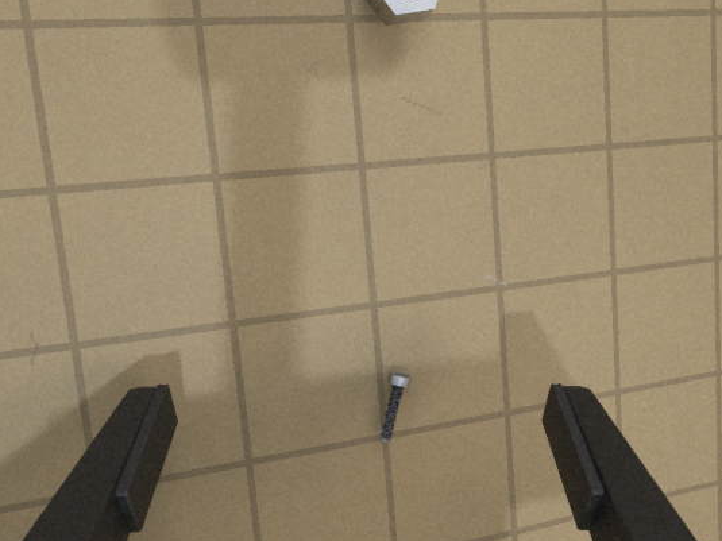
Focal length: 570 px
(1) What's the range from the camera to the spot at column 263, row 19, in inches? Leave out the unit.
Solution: 5
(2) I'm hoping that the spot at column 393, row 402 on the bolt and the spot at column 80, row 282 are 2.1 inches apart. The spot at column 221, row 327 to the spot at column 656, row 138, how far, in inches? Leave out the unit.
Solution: 4.9
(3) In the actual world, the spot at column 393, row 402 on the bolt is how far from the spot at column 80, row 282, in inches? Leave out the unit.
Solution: 3
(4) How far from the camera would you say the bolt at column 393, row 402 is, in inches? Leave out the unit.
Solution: 5.5
